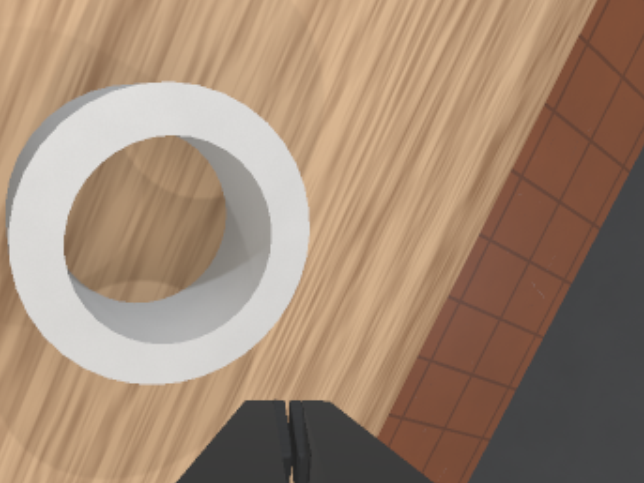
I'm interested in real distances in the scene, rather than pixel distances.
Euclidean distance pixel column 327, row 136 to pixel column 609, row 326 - 45.2cm.
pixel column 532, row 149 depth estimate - 34.4cm.
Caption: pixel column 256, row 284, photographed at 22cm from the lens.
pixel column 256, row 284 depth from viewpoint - 22cm.
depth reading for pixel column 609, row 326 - 60.4cm.
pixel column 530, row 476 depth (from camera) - 60.2cm.
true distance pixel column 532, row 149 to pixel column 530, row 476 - 40.8cm.
